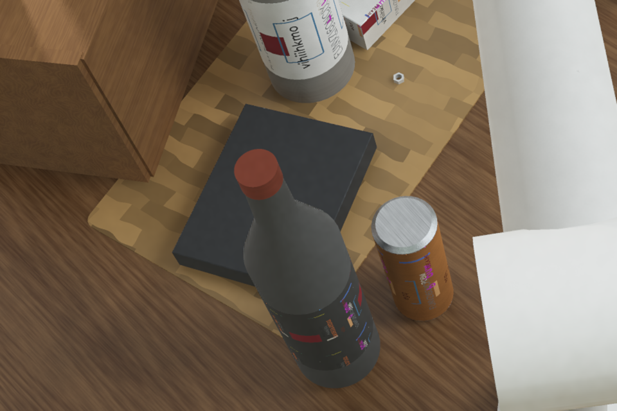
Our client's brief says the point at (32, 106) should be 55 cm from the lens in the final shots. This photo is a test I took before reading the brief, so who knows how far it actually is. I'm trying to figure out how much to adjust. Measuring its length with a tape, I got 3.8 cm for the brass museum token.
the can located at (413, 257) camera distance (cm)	96
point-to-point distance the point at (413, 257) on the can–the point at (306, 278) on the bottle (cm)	11
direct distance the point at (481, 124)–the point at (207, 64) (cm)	30
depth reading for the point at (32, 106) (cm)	113
